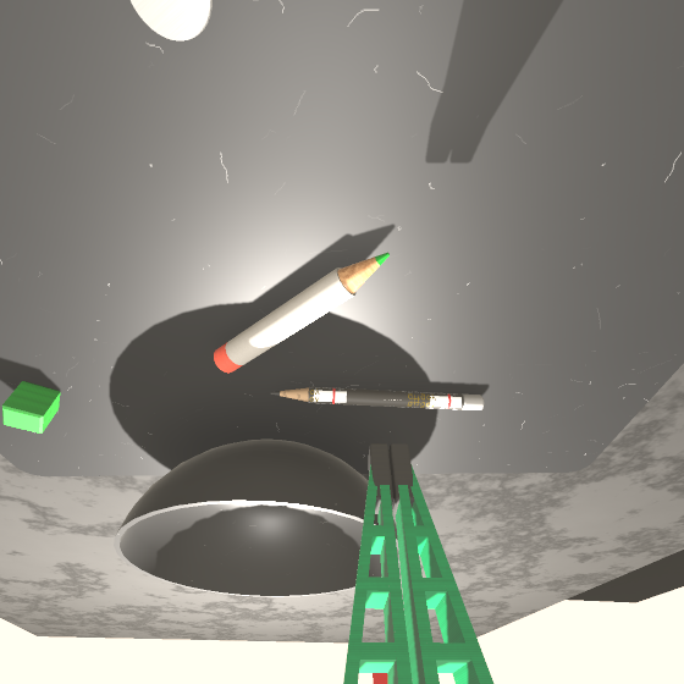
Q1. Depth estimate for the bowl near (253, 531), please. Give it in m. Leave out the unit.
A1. 0.294

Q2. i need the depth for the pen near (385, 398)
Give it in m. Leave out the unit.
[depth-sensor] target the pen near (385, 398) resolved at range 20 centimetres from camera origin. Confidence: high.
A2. 0.2

